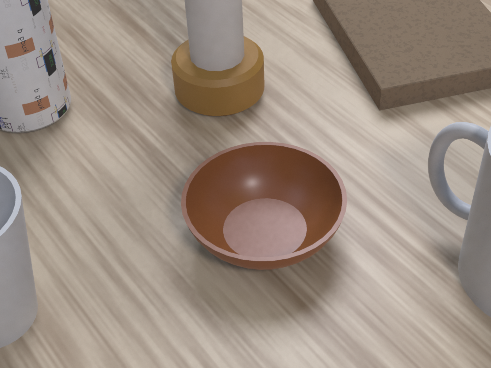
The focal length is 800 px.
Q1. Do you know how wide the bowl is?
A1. about 10.3 cm

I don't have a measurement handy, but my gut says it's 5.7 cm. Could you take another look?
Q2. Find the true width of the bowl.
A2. about 10.3 cm

